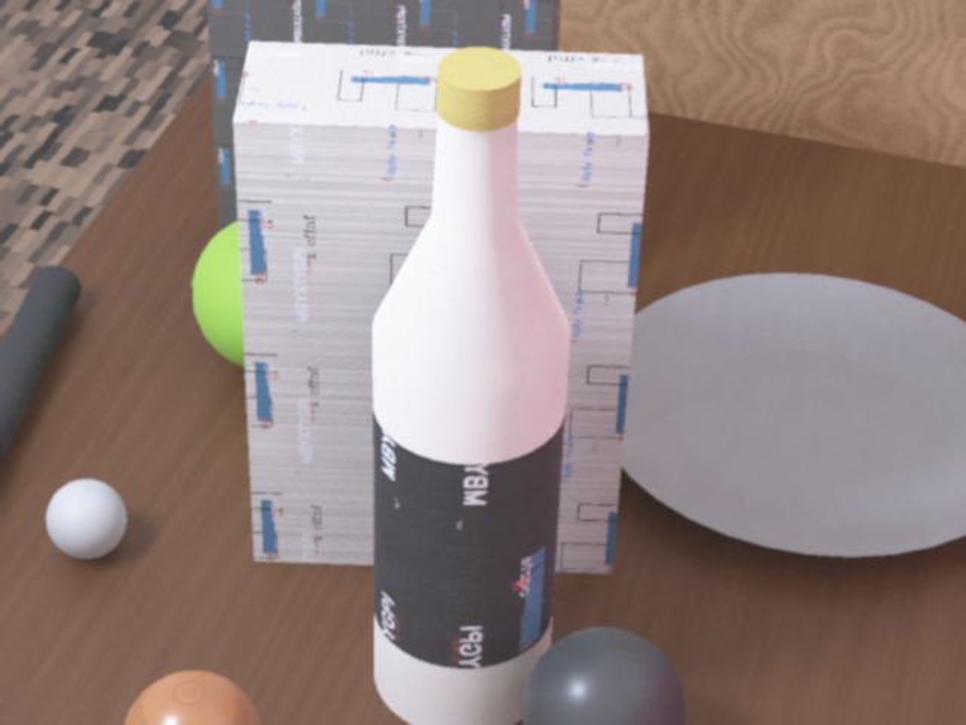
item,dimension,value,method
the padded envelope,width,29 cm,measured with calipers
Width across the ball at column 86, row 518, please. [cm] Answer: 3.5 cm
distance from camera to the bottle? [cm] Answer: 84.5 cm
